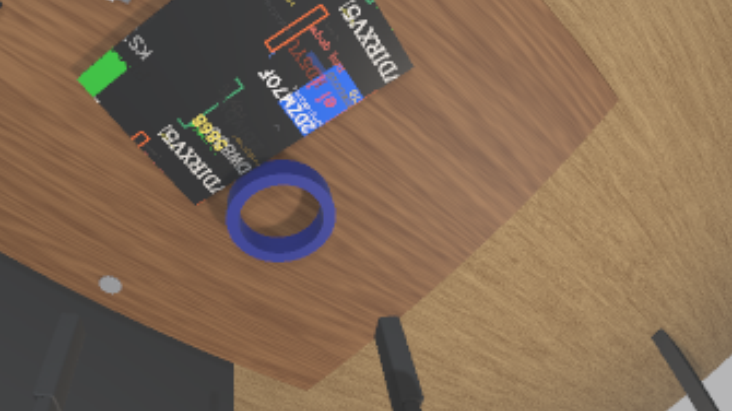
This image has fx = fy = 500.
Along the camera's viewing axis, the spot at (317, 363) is 0.607 m out.
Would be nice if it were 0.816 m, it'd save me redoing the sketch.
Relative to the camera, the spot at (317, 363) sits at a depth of 0.607 m.
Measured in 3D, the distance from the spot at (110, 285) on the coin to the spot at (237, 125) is 0.236 m.
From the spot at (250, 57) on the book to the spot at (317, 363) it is 0.4 m.
